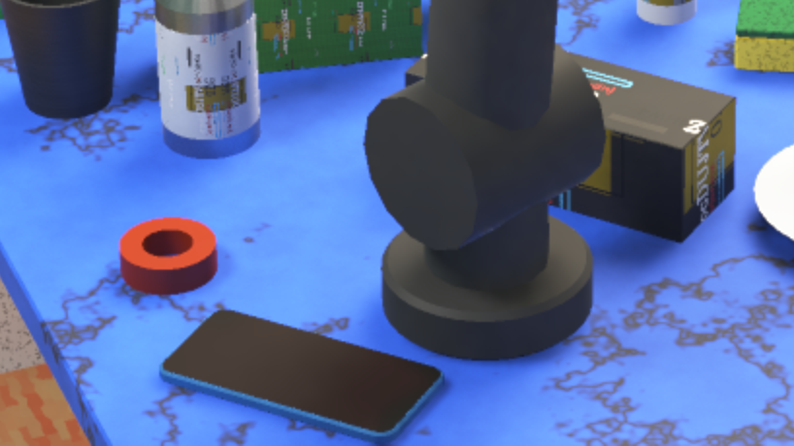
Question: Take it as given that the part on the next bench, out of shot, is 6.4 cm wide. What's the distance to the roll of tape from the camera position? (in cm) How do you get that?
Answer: Actual size ≈ 5.9 cm
Edges: (121, 255), (216, 255)
Size in pixels = 216 − 121 = 95 px
Focal length ≈ 3760 px
Depth = focal length × actual size / size in pixels = 3760 × 5.9 / 95 = 233.5 cm
